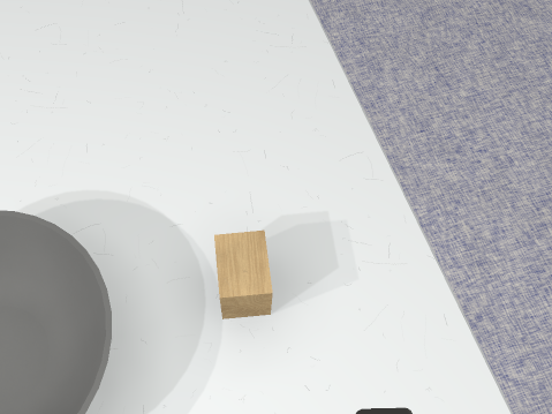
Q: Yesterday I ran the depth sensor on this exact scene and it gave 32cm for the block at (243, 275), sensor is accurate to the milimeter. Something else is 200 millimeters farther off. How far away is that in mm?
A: 520
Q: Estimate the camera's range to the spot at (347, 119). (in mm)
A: 410
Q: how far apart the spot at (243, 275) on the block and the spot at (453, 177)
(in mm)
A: 901
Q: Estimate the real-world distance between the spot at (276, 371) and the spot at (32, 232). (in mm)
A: 151
